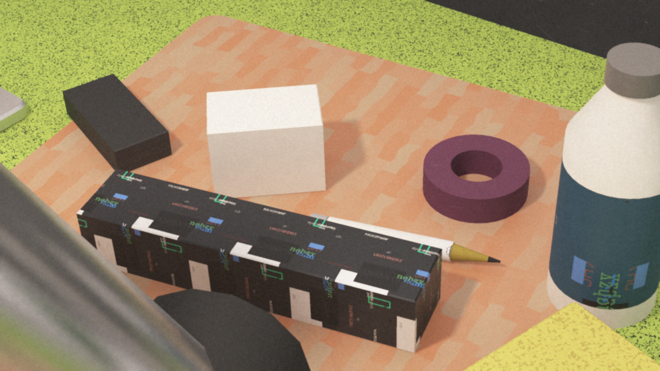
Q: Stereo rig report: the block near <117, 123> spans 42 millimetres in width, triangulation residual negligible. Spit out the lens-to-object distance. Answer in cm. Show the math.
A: Physical span ≈ 4.2 cm, as given
Edge pixels: (92, 144), (140, 103)
Span in the image = √((140 − 92)² + (144 − 103)²) = 63 px
Focal length ≈ 1130 px
Distance from the camera = focal length × physical span / span in the image = 1130 × 4.2 / 63 = 75.3 cm
